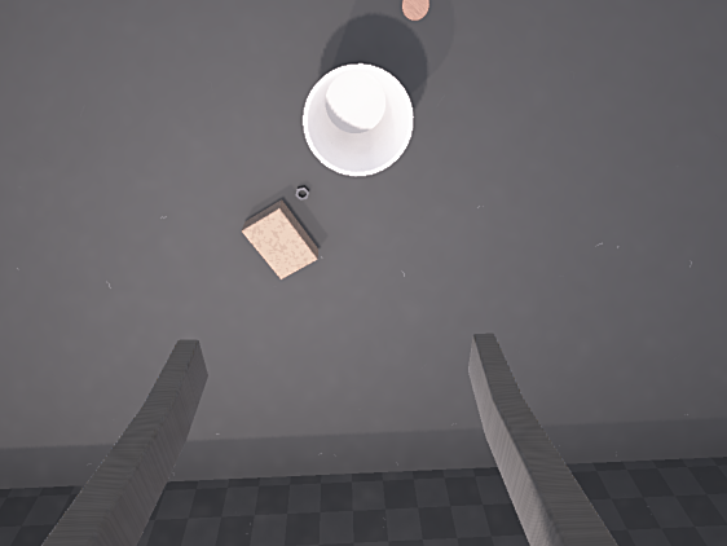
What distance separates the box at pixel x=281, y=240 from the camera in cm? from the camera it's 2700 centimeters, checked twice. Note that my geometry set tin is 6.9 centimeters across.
That 2700 centimeters doesn't fit this picture. I'd estimate 52.6 centimeters.
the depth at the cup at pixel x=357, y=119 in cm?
48.5 centimeters
